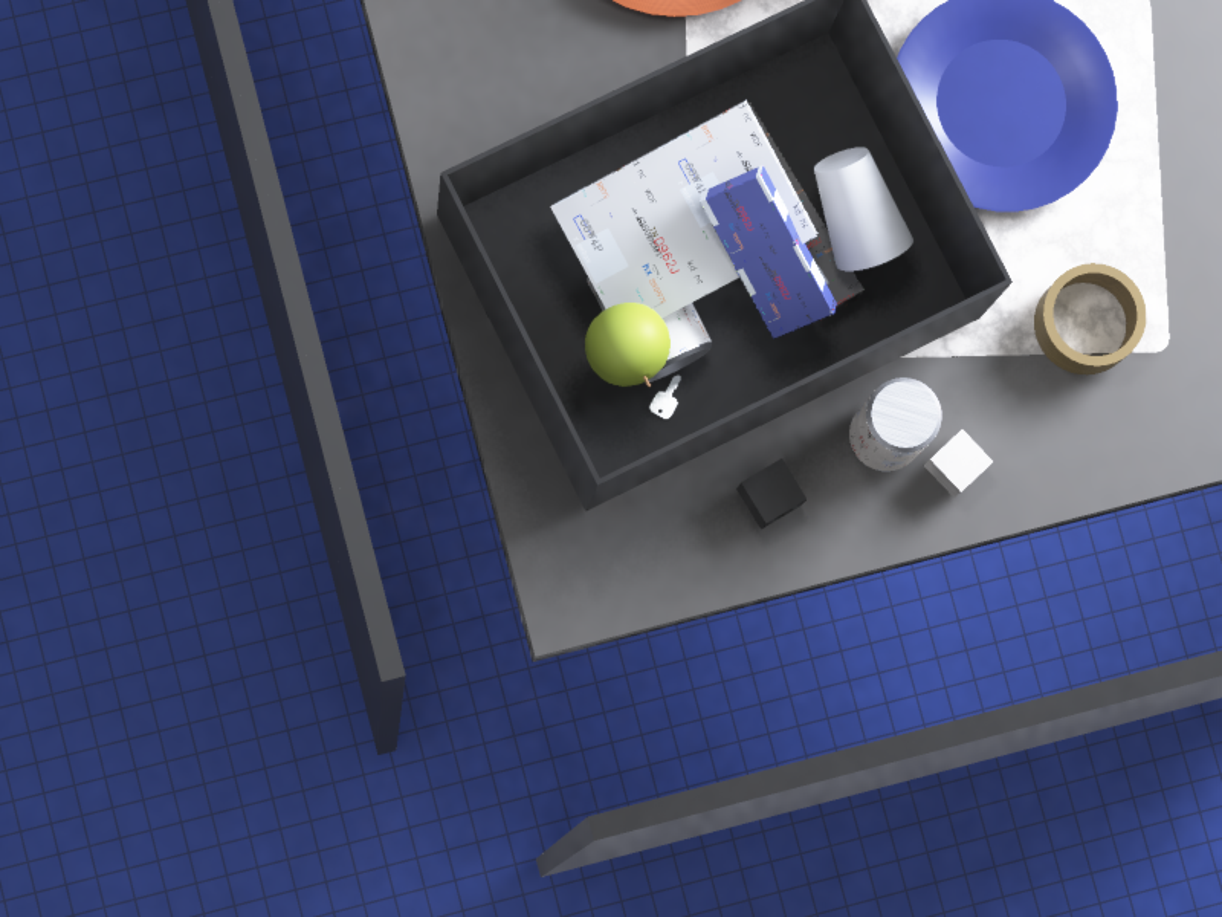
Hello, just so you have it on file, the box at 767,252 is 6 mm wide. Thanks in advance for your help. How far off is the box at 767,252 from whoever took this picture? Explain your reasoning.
6 mm can't be right, so I'll go by the picture.
Actual size ≈ 6.1 cm
Edge pixels: (737, 269), (798, 237)
Size in the image = √((798 − 737)² + (269 − 237)²) = 69 px
Focal length ≈ 3660 px
Depth = focal length × actual size / size in the image = 3660 × 6.1 / 69 = 323.6 cm
